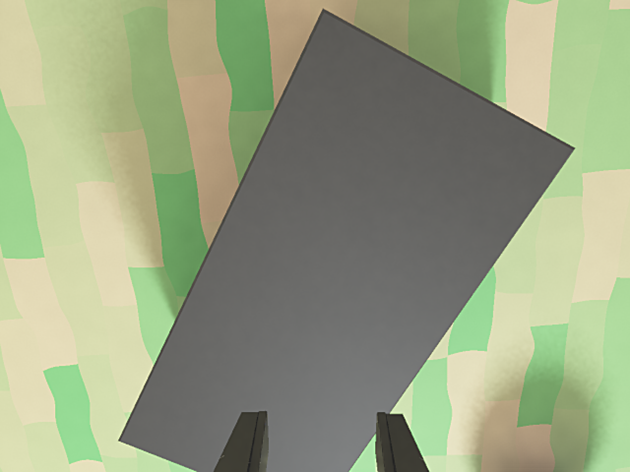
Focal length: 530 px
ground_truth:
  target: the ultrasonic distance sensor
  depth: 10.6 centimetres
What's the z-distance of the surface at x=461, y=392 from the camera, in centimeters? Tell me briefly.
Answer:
Maybe 27.5 centimetres.
